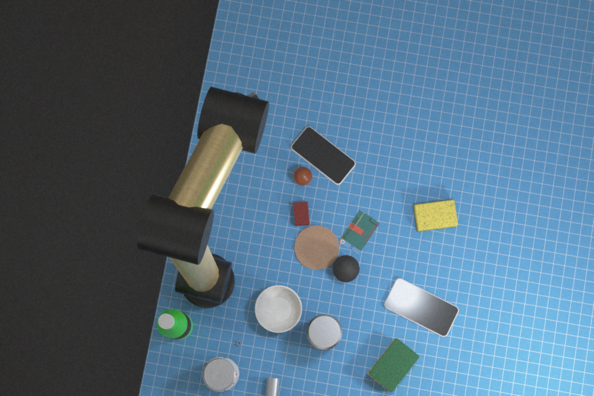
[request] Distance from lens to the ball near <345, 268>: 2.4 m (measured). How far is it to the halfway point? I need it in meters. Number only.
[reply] 1.2
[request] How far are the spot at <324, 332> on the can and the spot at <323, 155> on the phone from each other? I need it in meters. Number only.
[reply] 0.4
